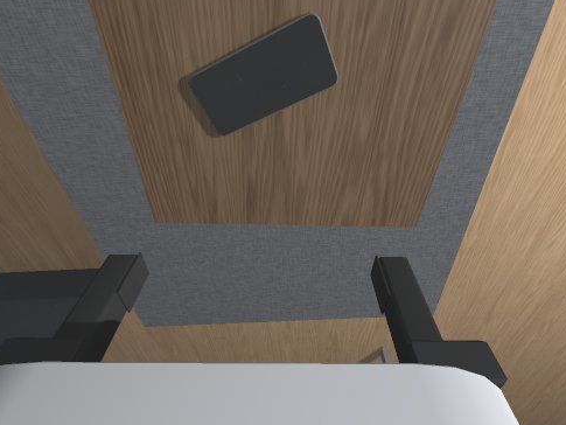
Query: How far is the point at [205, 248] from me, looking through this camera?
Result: 19.3 inches
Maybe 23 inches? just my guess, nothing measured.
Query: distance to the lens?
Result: 19.3 inches
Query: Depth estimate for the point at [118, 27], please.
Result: 12.2 inches
